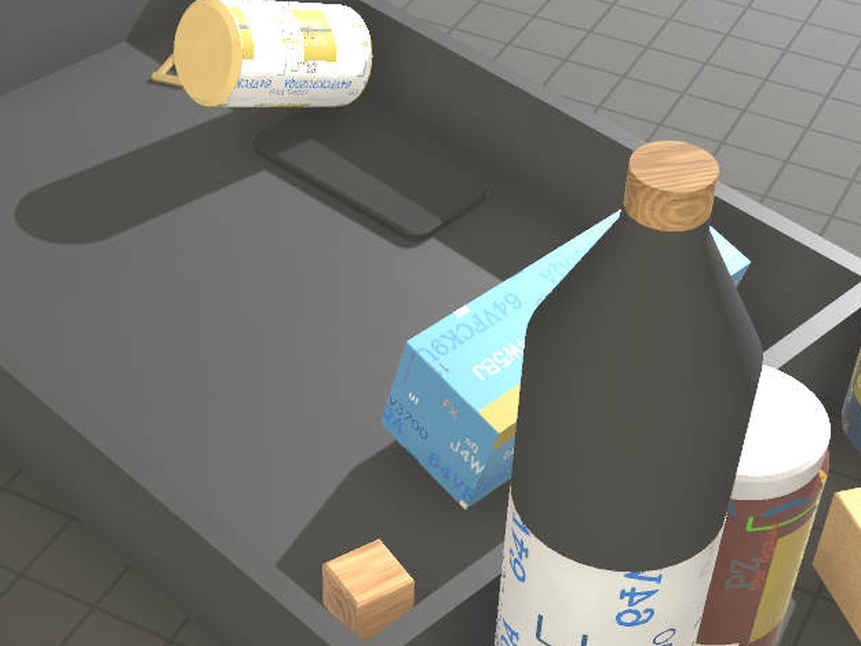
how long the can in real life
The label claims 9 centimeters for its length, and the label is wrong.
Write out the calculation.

Distance from the camera ≈ 103.9 cm
Opposite edges: (174, 51), (371, 51)
Size in pixels = 371 - 174 = 197 px
Focal length ≈ 1600 px
Actual size = distance from the camera · size in pixels / focal length = 103.9 · 197 / 1600 = 12.8 cm
